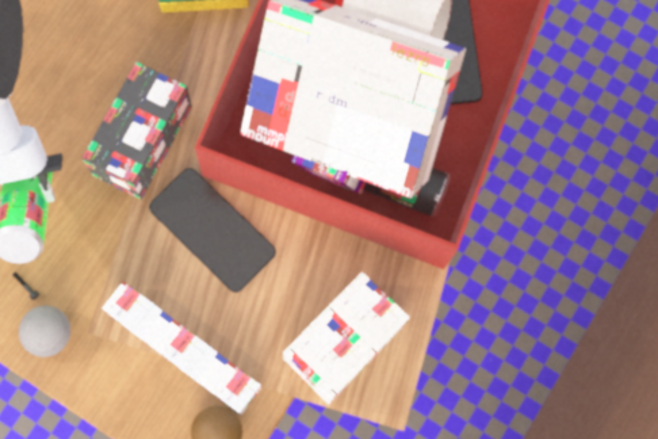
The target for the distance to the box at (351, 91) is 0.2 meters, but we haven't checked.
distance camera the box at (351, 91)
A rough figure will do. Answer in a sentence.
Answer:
It's 1.2 meters away.
